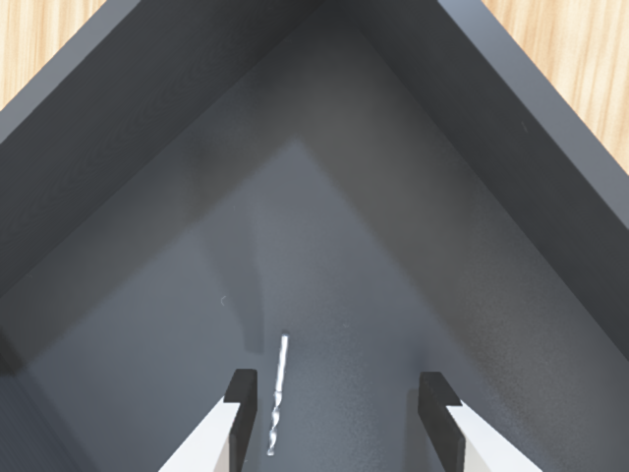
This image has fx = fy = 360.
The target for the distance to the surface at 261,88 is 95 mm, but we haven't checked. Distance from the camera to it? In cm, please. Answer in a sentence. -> The z-distance from the camera to the surface at 261,88 is 15.6 cm.
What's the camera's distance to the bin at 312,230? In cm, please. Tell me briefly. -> The depth at the bin at 312,230 is 15.5 cm.
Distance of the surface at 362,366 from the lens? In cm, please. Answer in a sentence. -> The range from the camera to the surface at 362,366 is 15.5 cm.
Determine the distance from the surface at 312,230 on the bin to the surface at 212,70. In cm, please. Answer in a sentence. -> The 3D distance between the surface at 312,230 on the bin and the surface at 212,70 comes to 7.4 cm.
